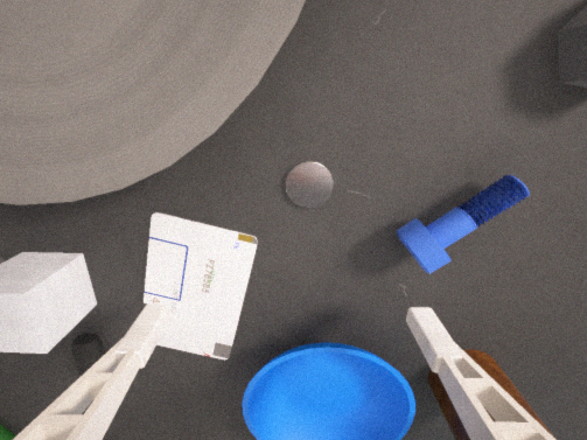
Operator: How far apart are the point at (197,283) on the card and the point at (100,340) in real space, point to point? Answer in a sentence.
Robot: The Euclidean distance from the point at (197,283) on the card to the point at (100,340) measures 7.6 centimeters.
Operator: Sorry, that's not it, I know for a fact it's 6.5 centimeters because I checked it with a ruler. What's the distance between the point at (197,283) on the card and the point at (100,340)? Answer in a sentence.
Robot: The vector from the point at (197,283) on the card to the point at (100,340) has a length of 6.5 centimeters.
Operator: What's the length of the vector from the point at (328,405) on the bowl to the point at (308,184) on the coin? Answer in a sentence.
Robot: Taking depth into account, the point at (328,405) on the bowl and the point at (308,184) on the coin are 12.3 centimeters apart.
